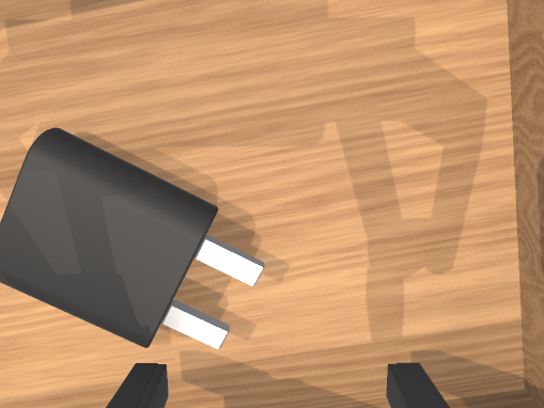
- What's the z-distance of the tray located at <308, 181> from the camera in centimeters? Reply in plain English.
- Measured from the camera, the tray located at <308, 181> is 12.3 cm away.
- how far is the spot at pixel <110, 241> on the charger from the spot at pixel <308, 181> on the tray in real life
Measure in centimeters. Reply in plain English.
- The 3D distance between the spot at pixel <308, 181> on the tray and the spot at pixel <110, 241> on the charger comes to 5.5 cm.
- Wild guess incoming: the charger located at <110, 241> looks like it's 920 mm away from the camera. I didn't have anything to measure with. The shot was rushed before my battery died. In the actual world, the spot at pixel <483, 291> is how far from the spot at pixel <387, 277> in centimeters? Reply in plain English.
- A straight line from the spot at pixel <483, 291> to the spot at pixel <387, 277> would be 2.9 cm long.
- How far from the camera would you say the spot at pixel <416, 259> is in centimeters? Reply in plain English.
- Measured from the camera, the spot at pixel <416, 259> is 12.8 cm away.
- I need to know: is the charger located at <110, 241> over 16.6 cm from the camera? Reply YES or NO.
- NO.
